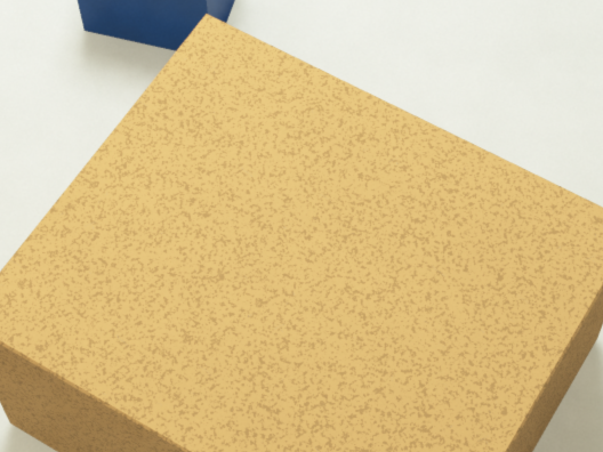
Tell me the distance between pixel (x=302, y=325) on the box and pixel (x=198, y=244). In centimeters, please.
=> 4.6
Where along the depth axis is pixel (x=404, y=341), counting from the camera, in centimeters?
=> 47.4
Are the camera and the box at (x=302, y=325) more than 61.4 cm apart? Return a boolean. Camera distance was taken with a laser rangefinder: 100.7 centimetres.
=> True
